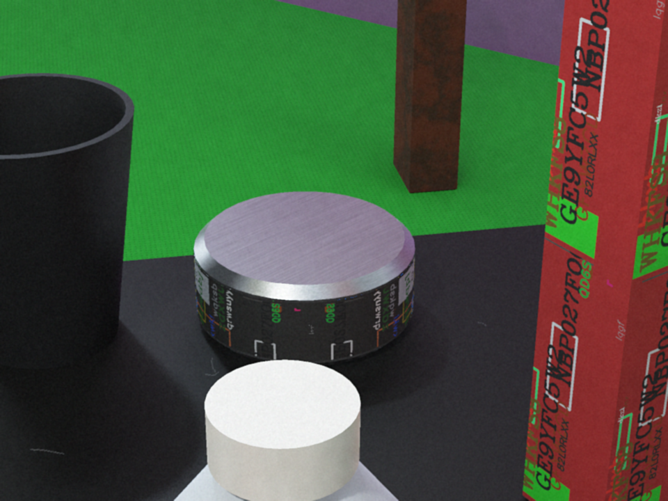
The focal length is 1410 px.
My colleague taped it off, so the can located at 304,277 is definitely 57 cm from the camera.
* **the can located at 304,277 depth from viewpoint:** 57 cm
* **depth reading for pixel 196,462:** 52.6 cm
